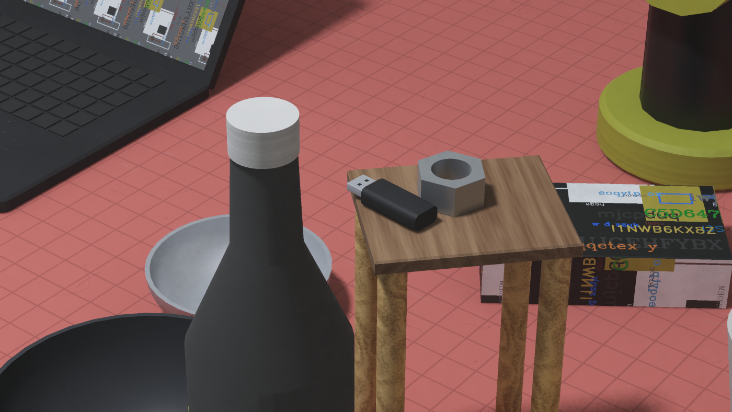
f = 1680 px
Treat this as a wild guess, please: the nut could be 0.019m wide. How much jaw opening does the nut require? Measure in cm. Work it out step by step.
Distance ≈ 83.6 cm
Endpoints: (417, 183), (484, 183)
Size in the image = 484 − 417 = 67 px
Real size = distance × size in the image / focal length = 83.6 × 67 / 1680 = 3.3 cm
